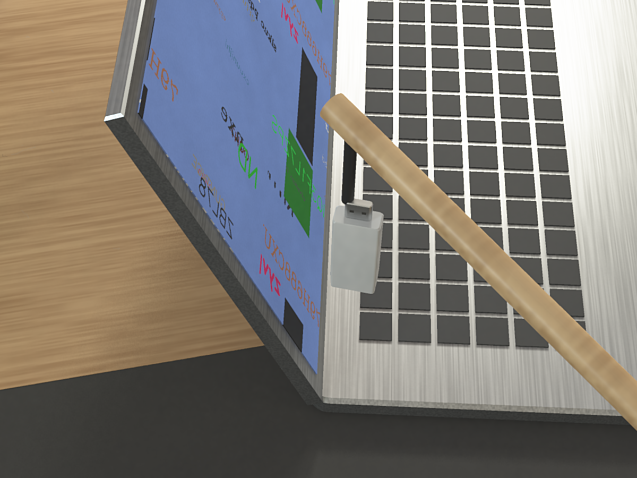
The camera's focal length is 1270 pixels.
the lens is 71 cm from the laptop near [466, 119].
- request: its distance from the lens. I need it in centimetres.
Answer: According to the information above, 71 centimetres.
